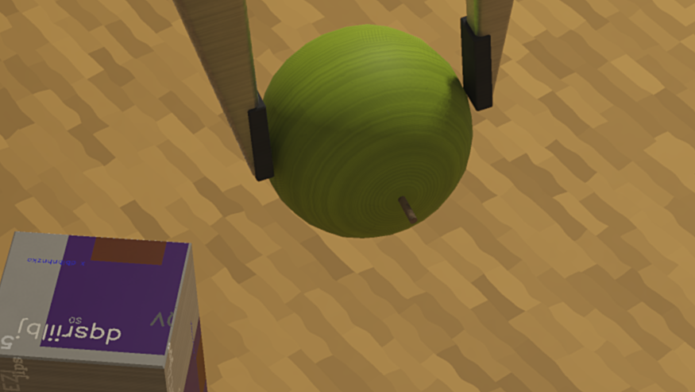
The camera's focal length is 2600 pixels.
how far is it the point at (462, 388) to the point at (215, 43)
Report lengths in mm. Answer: 464mm.
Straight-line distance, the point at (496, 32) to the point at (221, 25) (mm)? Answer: 96mm.
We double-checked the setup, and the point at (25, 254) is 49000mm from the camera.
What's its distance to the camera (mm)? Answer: That 49000mm doesn't fit this picture. I'd estimate 1018mm.
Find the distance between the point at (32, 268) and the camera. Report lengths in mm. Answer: 1013mm.
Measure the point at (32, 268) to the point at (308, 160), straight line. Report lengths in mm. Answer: 229mm.
